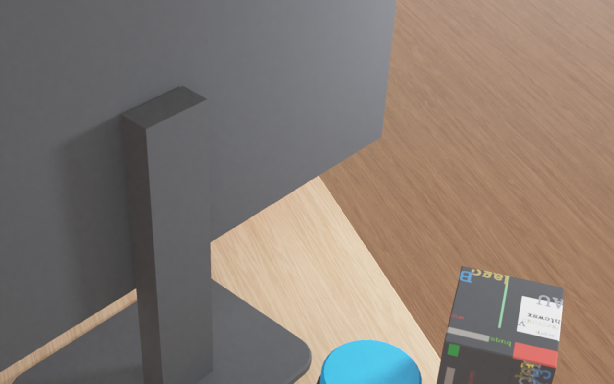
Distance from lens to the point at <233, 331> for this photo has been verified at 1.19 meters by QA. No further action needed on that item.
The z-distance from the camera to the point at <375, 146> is 3.78 meters.
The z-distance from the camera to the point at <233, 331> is 1.19 meters.
